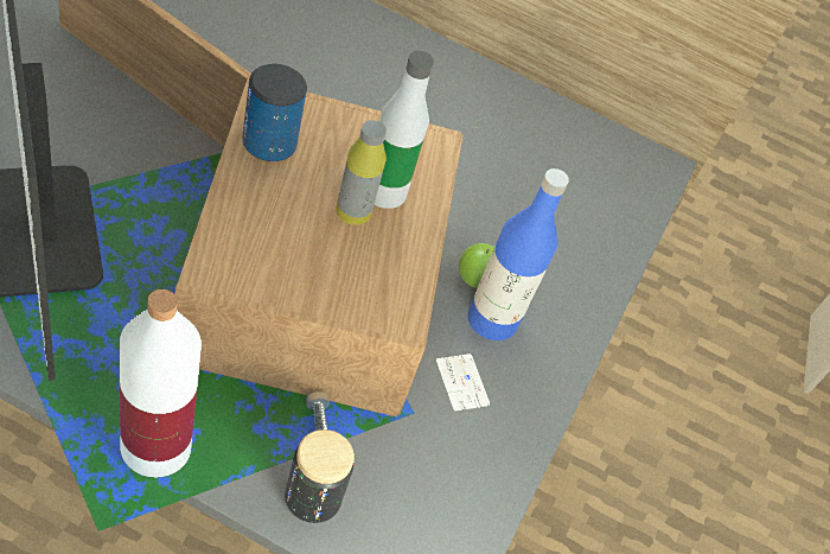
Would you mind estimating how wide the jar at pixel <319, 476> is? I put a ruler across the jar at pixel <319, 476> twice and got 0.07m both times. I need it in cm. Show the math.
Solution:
Actual size ≈ 7.0 cm (as stated)
No estimate is needed, so the answer is 7.0 cm.
